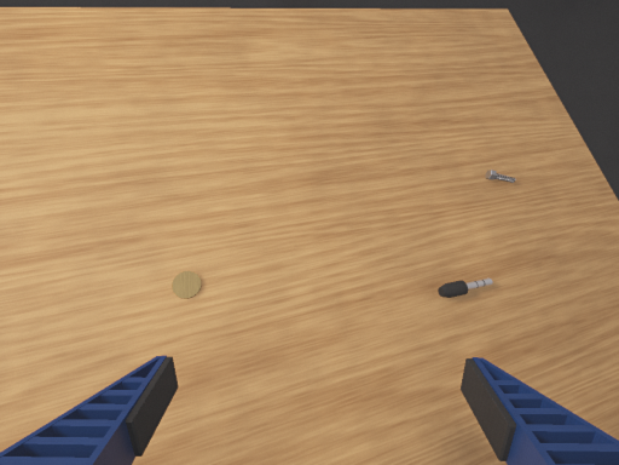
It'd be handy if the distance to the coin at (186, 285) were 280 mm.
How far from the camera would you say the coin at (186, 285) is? around 235 mm
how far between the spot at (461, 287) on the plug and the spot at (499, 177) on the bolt around 137 mm
